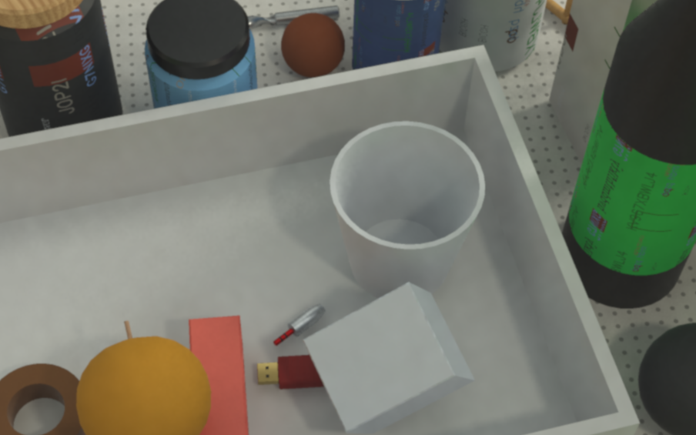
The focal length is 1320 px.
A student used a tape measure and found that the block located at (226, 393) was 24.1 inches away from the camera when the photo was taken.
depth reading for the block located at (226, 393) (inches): 24.1
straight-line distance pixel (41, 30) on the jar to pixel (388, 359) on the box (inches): 9
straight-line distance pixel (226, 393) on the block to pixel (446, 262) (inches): 4.9
